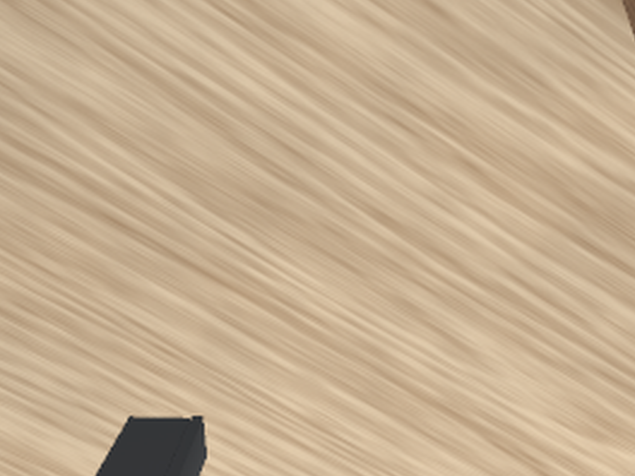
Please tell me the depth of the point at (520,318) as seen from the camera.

about 32.3cm

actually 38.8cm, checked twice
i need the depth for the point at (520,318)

38.8cm

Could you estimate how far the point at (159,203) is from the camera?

about 38.7cm

